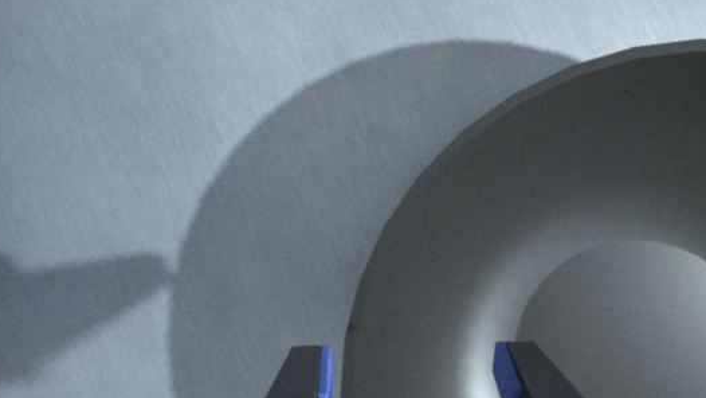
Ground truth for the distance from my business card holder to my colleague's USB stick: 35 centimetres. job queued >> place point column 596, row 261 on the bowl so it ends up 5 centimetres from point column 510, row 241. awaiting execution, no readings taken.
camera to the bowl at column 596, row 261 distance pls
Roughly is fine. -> roughly 18 centimetres
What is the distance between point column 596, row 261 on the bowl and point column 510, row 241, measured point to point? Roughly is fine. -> roughly 3 centimetres
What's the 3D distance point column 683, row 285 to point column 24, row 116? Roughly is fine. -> roughly 24 centimetres
